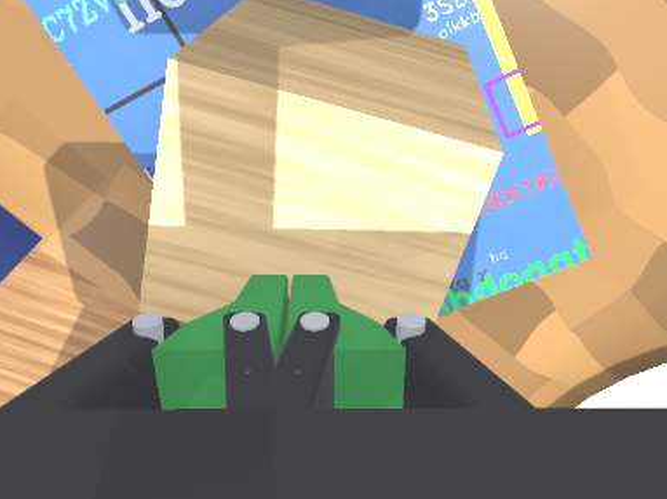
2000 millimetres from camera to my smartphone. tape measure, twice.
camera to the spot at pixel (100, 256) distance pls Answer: Around 279 millimetres.
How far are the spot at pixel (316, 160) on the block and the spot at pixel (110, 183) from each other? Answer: Around 157 millimetres.
